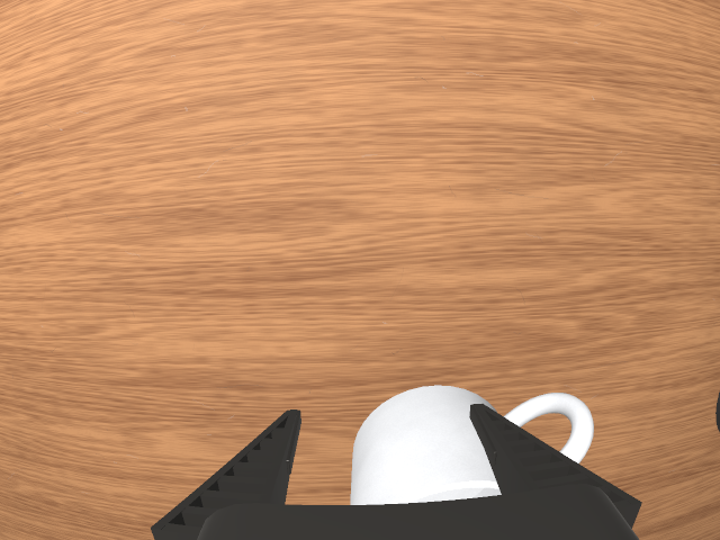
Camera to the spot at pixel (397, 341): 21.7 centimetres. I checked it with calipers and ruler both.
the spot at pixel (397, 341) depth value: 21.7 centimetres
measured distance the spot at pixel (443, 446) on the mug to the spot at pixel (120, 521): 23.8 centimetres
